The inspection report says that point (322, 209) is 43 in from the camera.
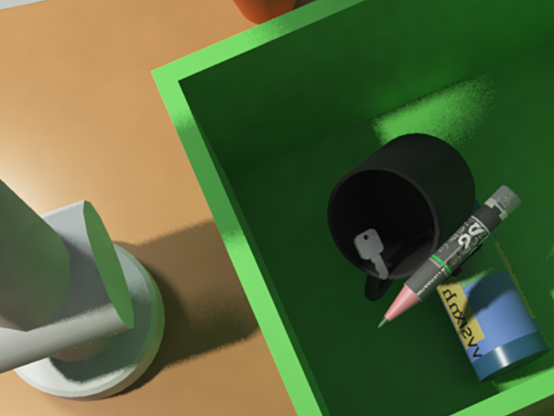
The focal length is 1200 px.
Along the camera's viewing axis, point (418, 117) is 44 in out.
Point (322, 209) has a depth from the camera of 43 in.
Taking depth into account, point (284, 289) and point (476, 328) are 7 in apart.
